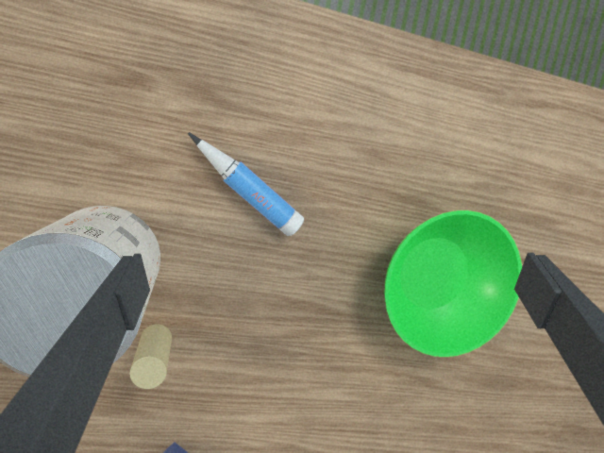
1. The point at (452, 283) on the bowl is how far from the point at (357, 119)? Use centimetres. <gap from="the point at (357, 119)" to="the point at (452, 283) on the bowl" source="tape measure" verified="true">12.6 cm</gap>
12.6
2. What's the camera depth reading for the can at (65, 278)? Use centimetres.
16
